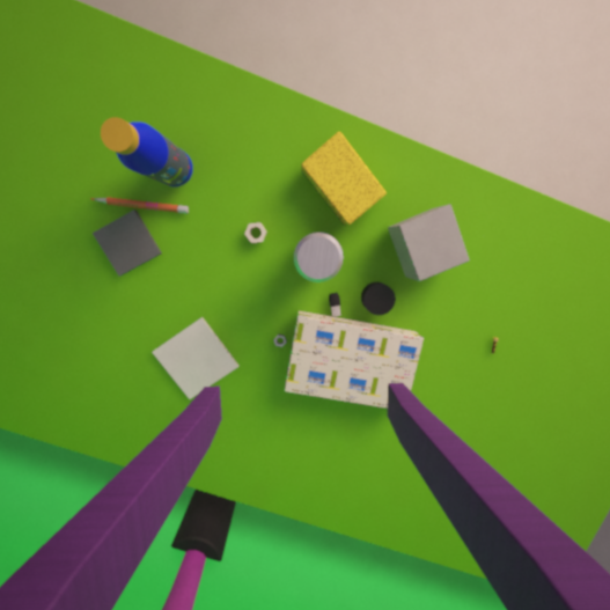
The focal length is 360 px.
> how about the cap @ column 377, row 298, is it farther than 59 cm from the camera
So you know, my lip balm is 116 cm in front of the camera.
No.
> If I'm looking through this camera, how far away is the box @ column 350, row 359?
It's 50 cm away.
